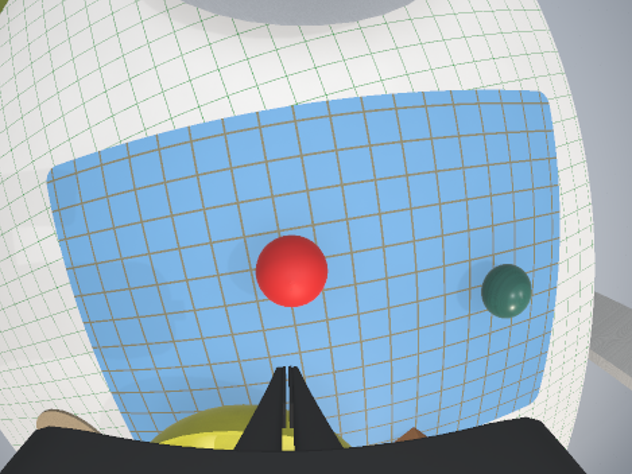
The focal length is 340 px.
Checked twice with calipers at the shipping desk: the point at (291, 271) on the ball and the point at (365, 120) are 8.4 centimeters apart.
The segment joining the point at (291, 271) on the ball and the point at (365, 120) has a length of 8.4 centimeters.
